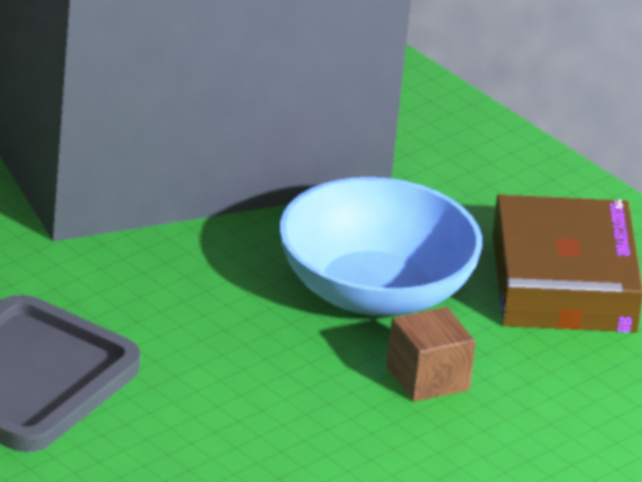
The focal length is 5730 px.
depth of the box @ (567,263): 3.1 m
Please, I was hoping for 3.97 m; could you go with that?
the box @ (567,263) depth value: 3.1 m
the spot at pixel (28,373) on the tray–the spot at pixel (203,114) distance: 0.19 m
